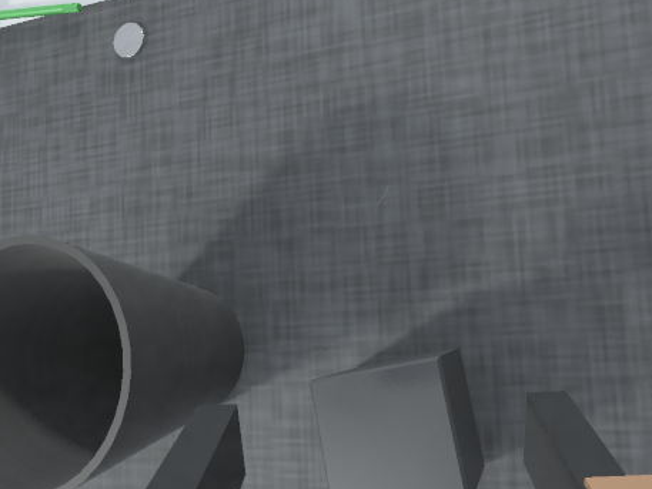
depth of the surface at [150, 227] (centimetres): 28.8
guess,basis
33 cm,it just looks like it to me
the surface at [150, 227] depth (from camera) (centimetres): 28.8
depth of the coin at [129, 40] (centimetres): 30.7
